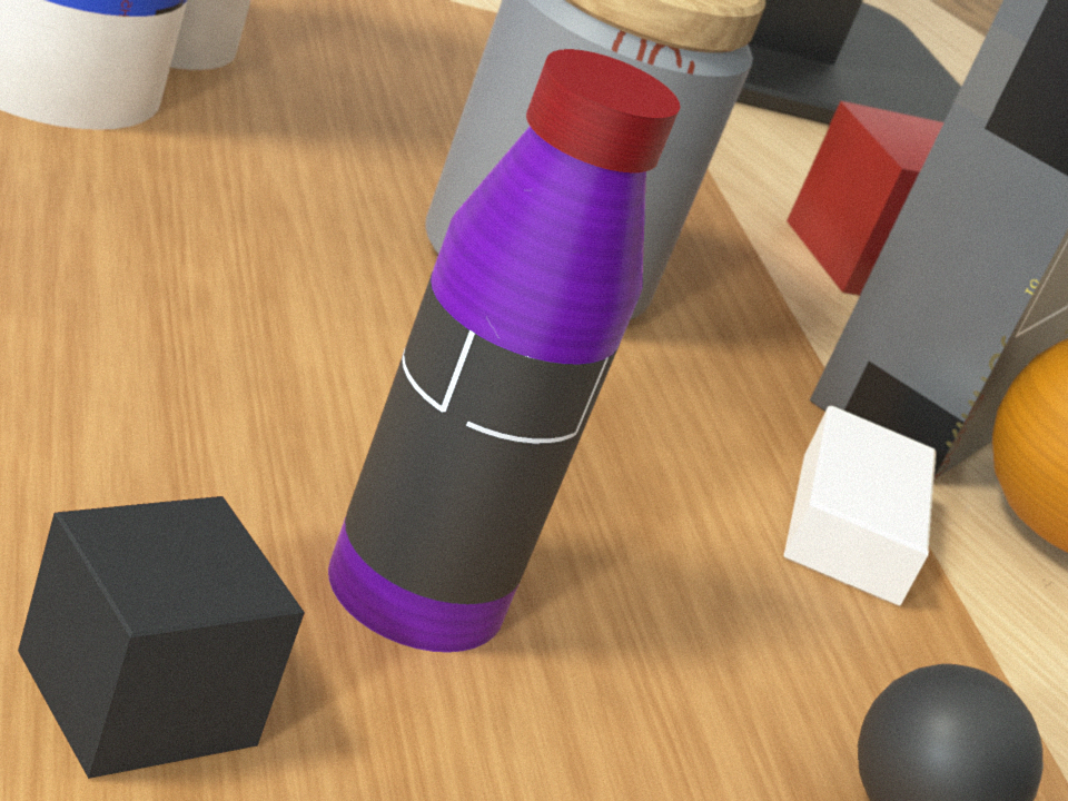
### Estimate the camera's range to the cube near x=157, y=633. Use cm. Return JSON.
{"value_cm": 36.5}

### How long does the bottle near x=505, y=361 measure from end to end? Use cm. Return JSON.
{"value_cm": 14.4}

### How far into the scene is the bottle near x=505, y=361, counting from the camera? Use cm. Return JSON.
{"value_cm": 41.1}

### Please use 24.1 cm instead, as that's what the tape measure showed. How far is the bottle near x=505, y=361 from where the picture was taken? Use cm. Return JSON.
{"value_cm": 24.1}

